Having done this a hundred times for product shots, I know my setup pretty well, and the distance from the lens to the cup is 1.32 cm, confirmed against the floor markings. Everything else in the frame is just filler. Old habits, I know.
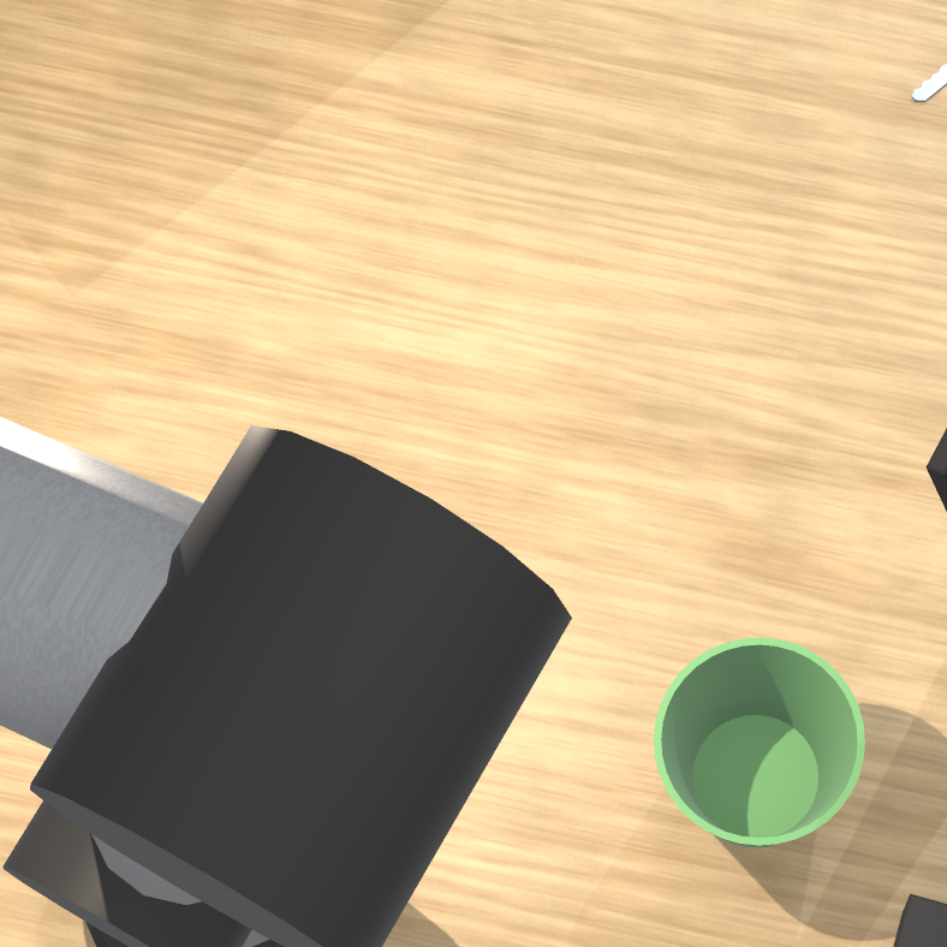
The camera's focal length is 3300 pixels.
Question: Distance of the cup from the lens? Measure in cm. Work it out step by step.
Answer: 1.32 cm can't be right, so I'll go by the picture.
Real span ≈ 8.3 cm
Endpoints: (685, 667), (833, 815)
Span in the image = sqrt((833 - 685)^2 + (815 - 667)^2) = 209 px
Depth = focal length * real span / span in the image = 3300 * 8.3 / 209 = 131.1 cm
